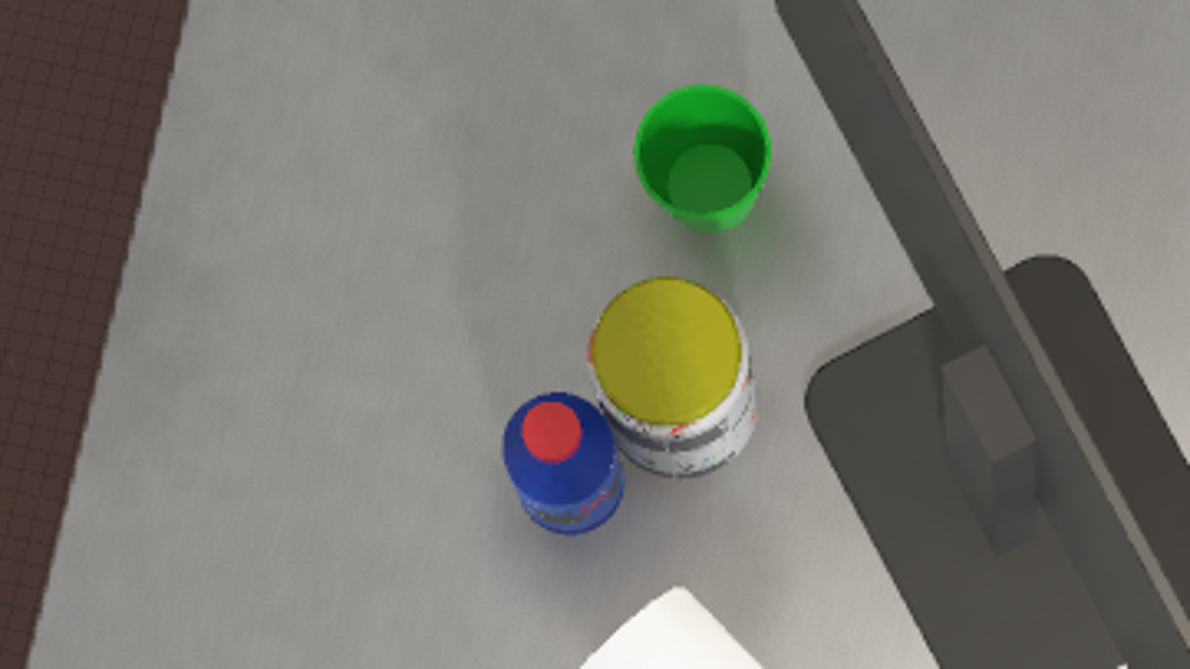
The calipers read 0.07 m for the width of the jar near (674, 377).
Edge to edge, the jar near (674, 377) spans 0.07 m.
